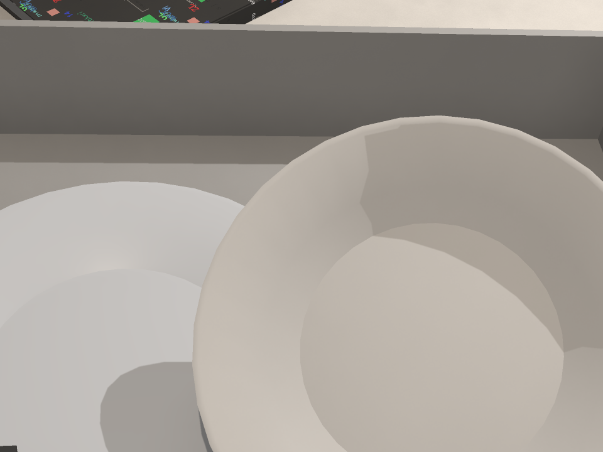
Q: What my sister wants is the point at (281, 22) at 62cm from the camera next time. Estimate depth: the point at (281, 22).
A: 60.7cm
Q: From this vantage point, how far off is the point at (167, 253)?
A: 45.9cm
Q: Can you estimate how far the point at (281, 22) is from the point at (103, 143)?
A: 15.6cm
